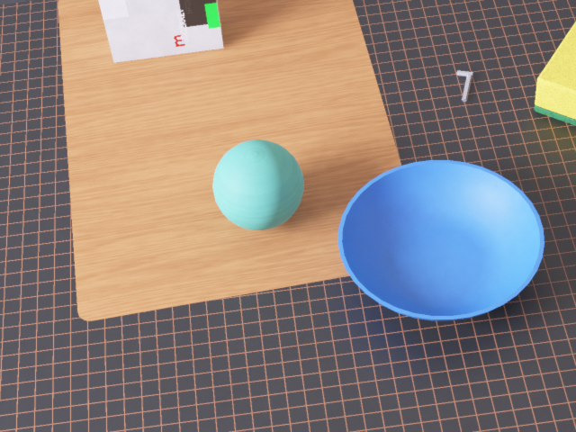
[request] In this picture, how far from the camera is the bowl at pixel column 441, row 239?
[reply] 950 mm.
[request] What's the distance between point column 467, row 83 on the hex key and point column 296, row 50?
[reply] 153 mm.
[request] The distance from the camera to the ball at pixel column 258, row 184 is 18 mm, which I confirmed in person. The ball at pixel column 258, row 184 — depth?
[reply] Roughly 924 mm. The 18 mm figure must have the wrong number or unit.
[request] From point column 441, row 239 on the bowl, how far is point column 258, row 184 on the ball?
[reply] 144 mm.
